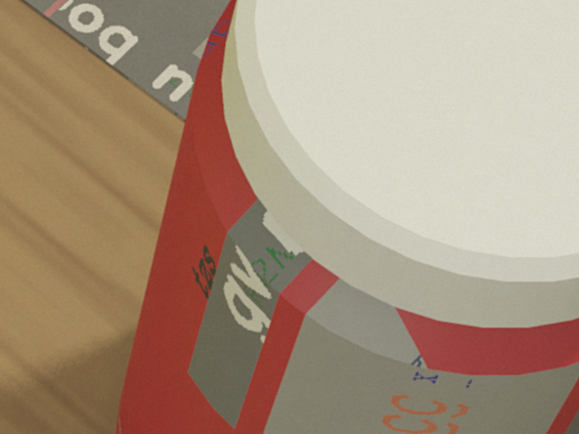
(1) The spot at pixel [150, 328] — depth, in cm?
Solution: 34
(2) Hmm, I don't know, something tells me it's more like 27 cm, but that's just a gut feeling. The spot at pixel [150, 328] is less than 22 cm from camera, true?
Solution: No.
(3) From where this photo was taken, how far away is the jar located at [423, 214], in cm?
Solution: 27
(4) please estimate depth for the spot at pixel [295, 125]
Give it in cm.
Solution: 28
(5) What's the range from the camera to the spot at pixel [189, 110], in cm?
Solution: 30
